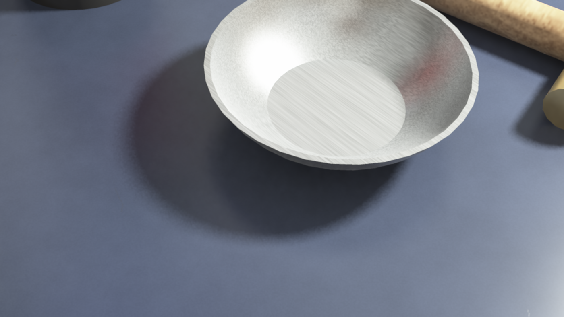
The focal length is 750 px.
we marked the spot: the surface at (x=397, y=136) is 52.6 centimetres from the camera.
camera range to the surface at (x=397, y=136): 52.6 centimetres
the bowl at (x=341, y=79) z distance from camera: 56.5 centimetres
